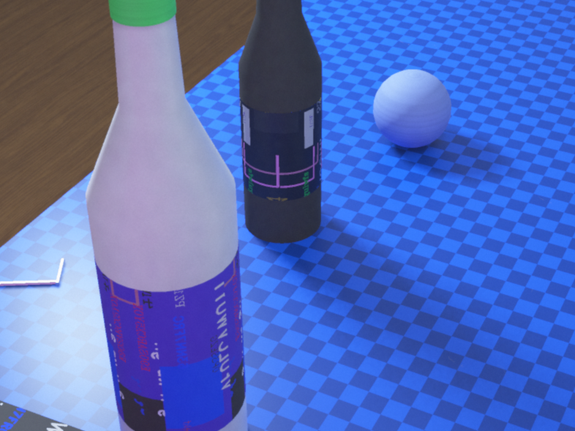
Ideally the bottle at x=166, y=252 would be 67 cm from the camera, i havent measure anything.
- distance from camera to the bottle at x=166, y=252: 51 cm.
